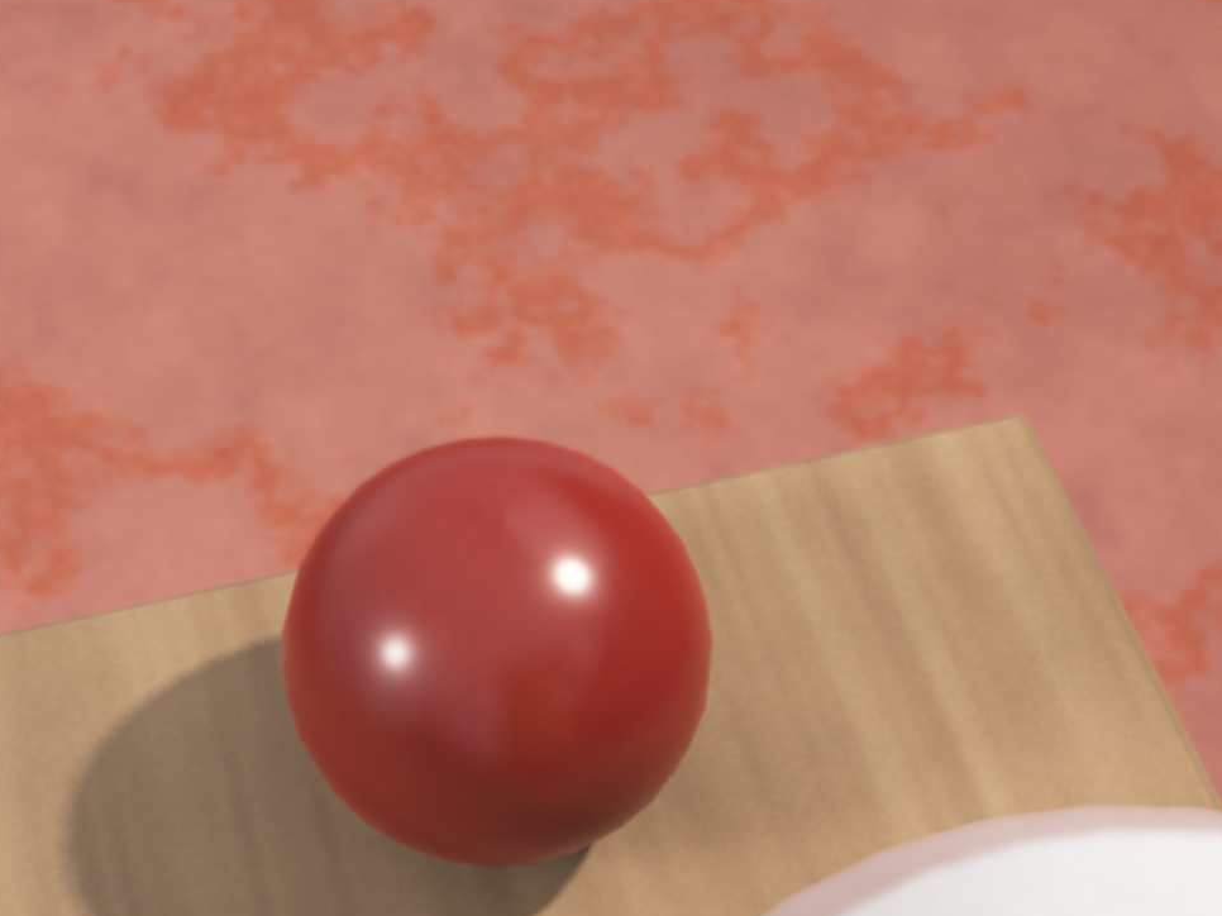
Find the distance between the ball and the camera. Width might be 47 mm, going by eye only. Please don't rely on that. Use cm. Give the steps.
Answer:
Real size ≈ 4.1 cm
Edge pixels: (282, 652), (711, 652)
Apparent size = 711 - 282 = 429 px
Focal length ≈ 2640 px
Depth = focal length · real size / apparent size = 2640 · 4.1 / 429 = 25.2 cm
